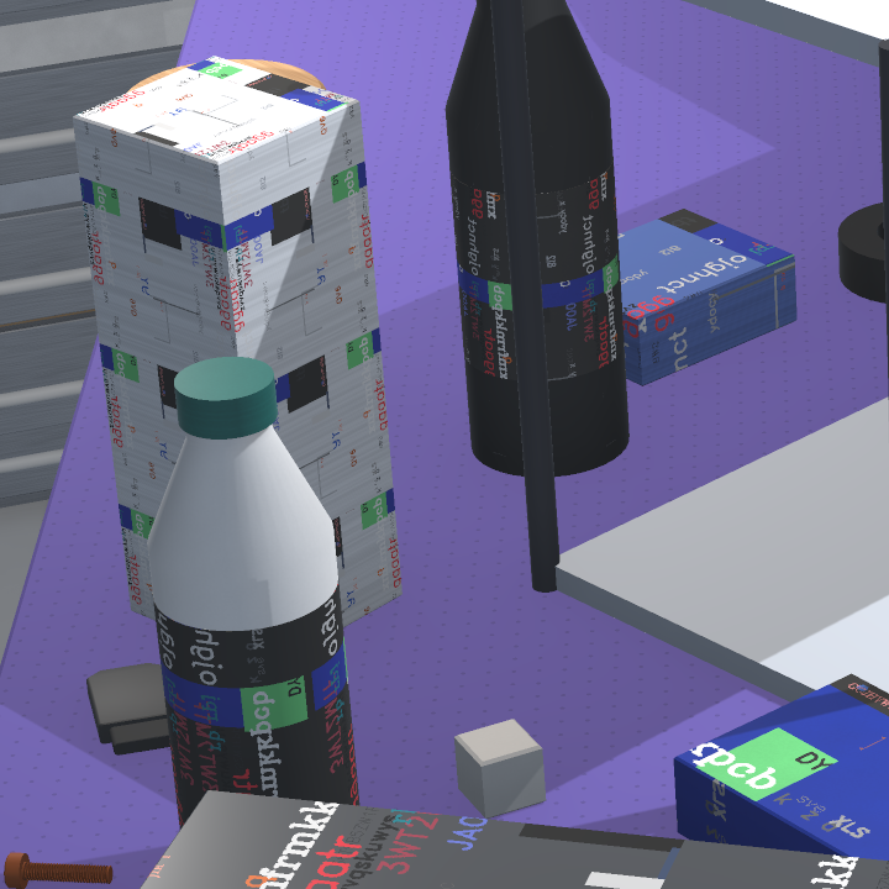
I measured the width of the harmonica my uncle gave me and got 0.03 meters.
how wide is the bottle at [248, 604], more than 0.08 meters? no
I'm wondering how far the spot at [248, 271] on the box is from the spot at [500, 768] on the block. 0.19 meters
